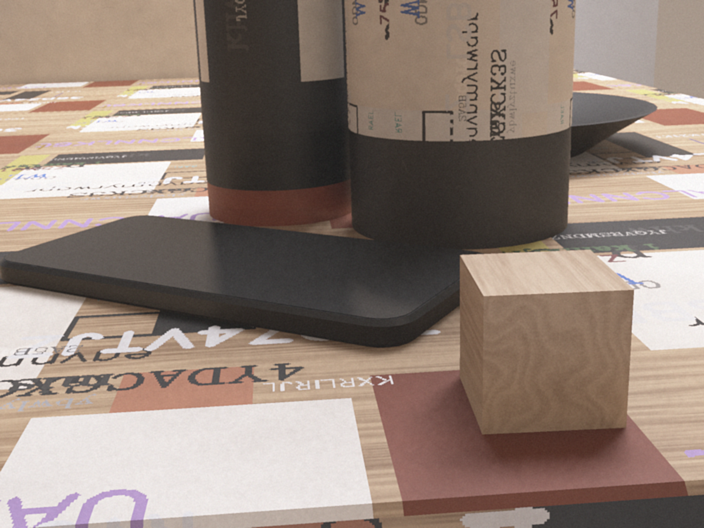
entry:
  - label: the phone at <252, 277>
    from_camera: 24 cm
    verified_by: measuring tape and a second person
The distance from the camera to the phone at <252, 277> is 24 cm.
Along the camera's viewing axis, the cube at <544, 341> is 16 cm out.
